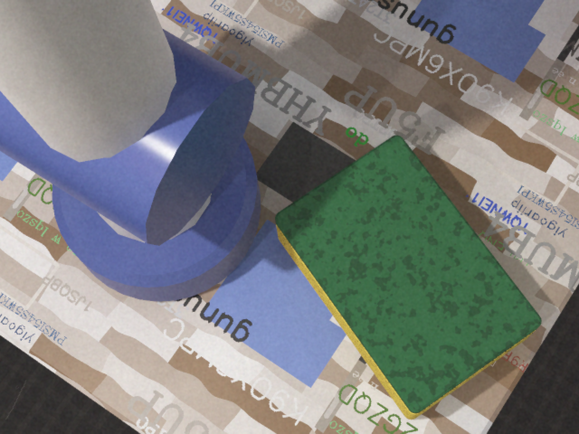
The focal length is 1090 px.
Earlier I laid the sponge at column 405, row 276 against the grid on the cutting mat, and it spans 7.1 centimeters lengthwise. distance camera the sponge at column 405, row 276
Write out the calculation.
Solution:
Real size ≈ 7.1 cm (given)
Edge pixels: (335, 174), (477, 373)
Apparent size = √((477 − 335)² + (373 − 174)²) = 244 px
Distance = focal length × real size ÷ apparent size = 1090 × 7.1 ÷ 244 = 31.7 cm
